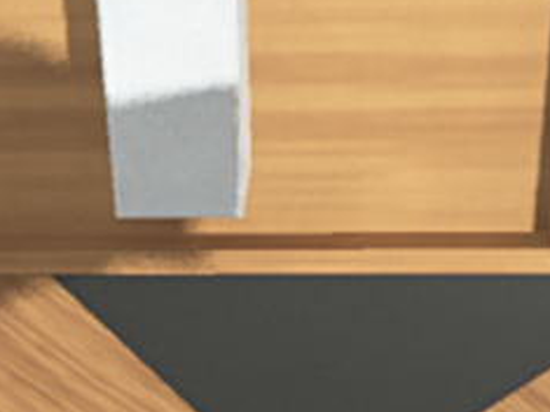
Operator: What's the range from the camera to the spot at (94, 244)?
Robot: 10.6 inches.
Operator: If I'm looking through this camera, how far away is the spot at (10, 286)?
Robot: 11.3 inches.
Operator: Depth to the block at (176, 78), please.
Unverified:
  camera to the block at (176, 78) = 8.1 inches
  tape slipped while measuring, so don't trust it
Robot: 8.8 inches.
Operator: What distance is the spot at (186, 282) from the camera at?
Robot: 11.1 inches.
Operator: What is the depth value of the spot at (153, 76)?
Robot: 8.8 inches.
